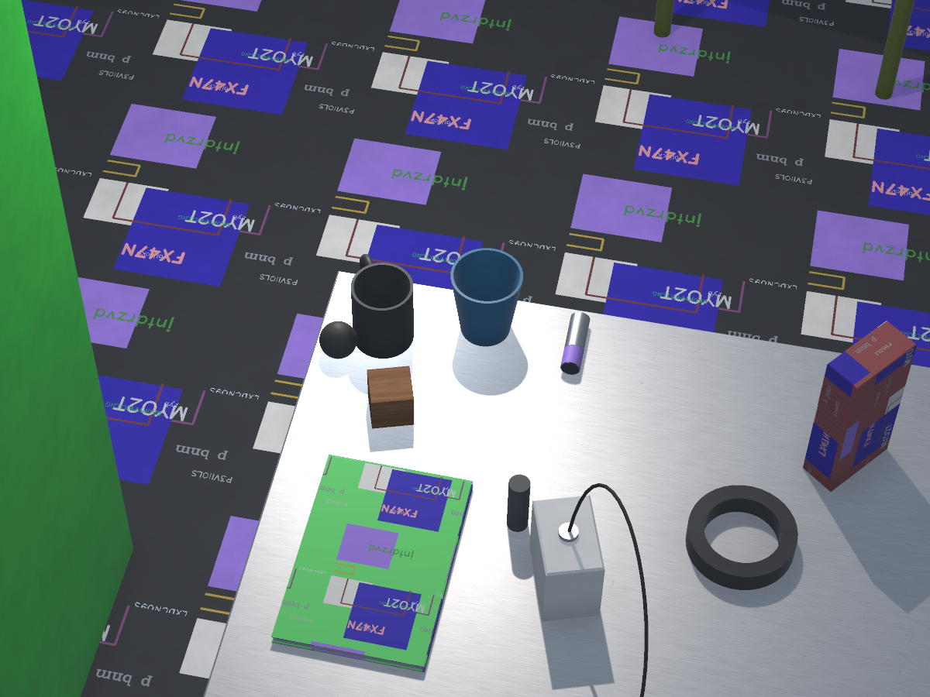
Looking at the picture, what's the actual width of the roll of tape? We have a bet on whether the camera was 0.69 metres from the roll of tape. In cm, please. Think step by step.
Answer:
Depth ≈ 207.3 cm
Edges: (687, 528), (795, 546)
Apparent size = √((795 - 687)² + (546 - 528)²) = 109 px
Focal length ≈ 2120 px
True size = depth · apparent size / focal length = 207.3 · 109 / 2120 = 10.7 cm
